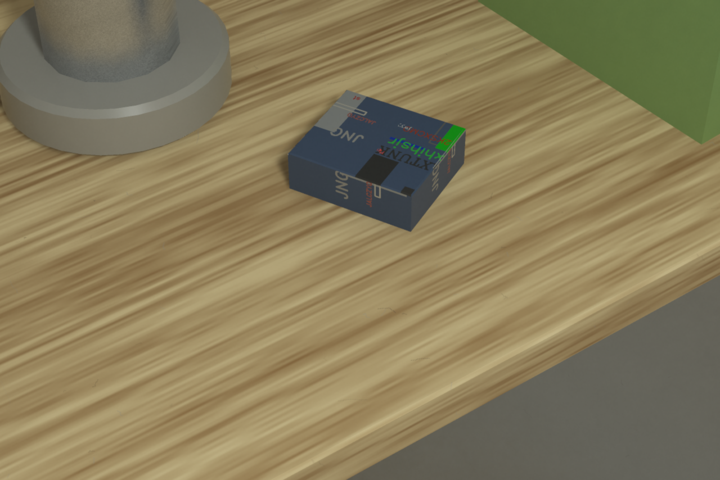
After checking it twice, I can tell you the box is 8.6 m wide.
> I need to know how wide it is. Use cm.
Roughly 8.6 centimeters. The 8.6 m figure must have the wrong number or unit.
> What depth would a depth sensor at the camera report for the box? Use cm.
I'd say 82.5 centimeters.
